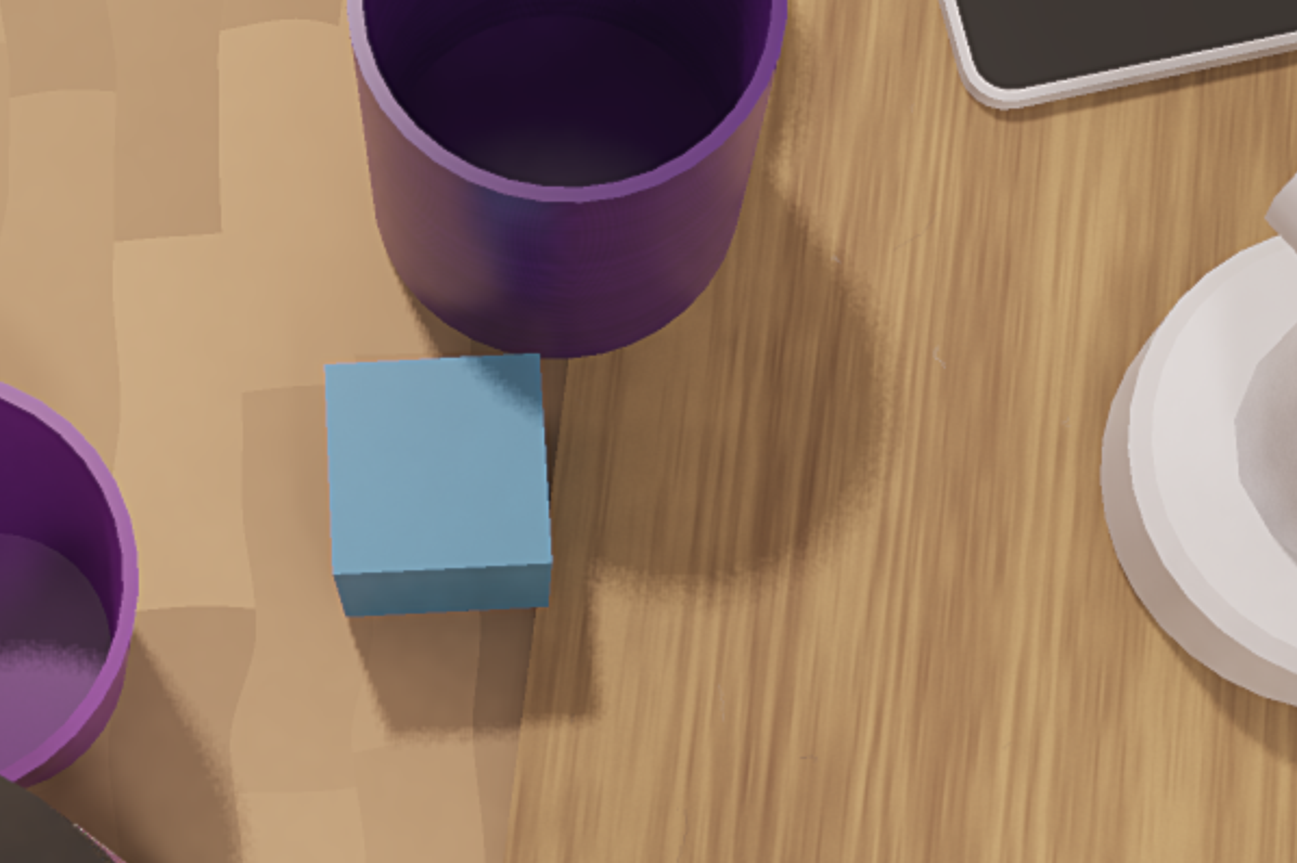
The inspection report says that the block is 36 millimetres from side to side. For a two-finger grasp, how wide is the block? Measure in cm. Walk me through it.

True size: about 3.6 cm, as given
So the width is 3.6 cm.
